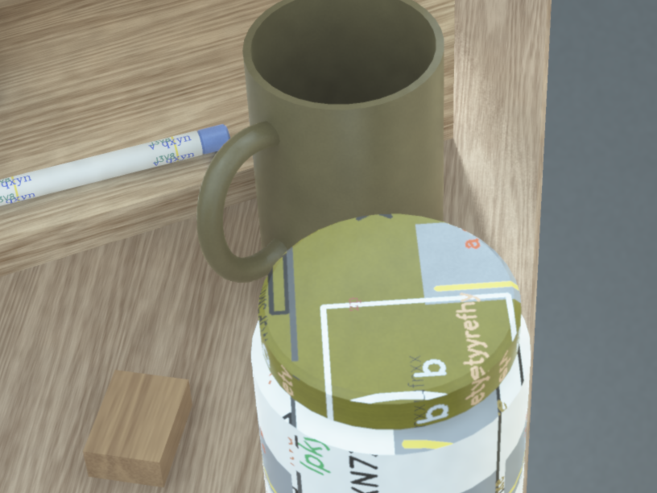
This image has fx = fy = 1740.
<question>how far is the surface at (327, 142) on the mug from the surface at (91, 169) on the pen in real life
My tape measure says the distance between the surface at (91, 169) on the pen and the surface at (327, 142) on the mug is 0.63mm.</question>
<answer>Roughly 136mm. The 0.63mm figure must have the wrong number or unit.</answer>
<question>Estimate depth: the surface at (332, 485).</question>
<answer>505mm.</answer>
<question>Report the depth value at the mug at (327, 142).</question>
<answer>631mm.</answer>
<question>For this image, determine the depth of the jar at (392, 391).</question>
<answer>480mm.</answer>
